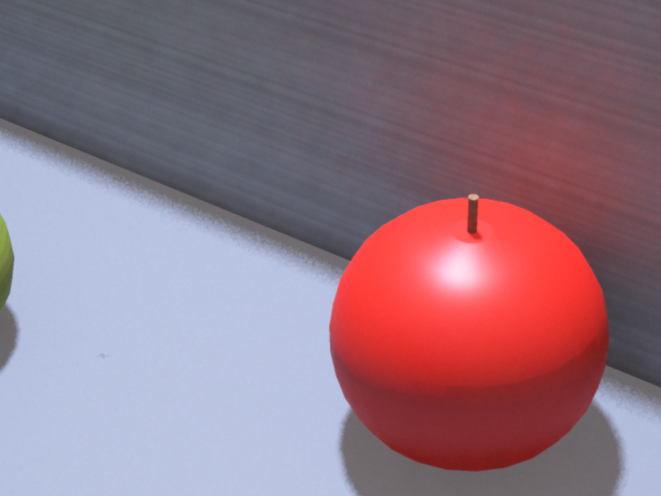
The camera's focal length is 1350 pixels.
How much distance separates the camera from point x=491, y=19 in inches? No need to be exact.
Looks like 14 inches.
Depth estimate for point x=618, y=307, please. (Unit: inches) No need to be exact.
Roughly 15 inches.
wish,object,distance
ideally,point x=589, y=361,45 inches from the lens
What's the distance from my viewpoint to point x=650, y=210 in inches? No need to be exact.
Close to 14 inches.
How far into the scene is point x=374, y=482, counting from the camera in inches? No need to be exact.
Roughly 14 inches from the viewpoint.
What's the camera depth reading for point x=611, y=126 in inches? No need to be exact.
Close to 14 inches.
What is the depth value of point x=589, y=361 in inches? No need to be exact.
The camera is 13 inches from point x=589, y=361.
